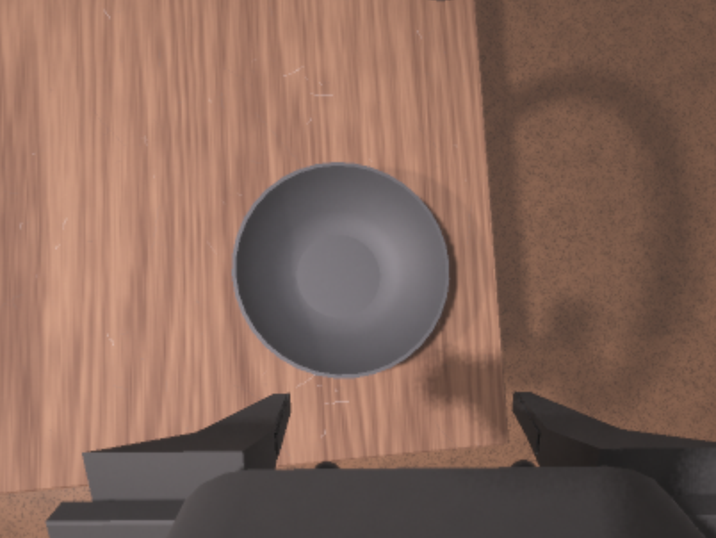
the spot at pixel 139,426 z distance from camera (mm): 396
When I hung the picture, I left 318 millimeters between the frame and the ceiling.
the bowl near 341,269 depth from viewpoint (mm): 438
